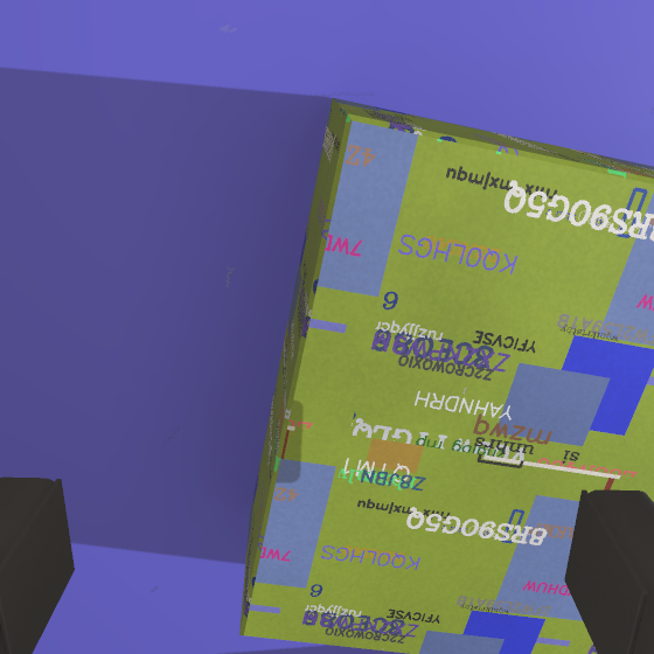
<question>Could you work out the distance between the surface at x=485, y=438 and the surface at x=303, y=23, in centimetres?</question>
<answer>9 cm</answer>
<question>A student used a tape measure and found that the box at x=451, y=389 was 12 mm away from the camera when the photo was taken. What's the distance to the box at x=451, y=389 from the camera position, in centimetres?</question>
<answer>12 mm can't be right. It looks like about 12 cm.</answer>
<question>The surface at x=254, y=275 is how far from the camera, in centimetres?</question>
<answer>15 cm</answer>
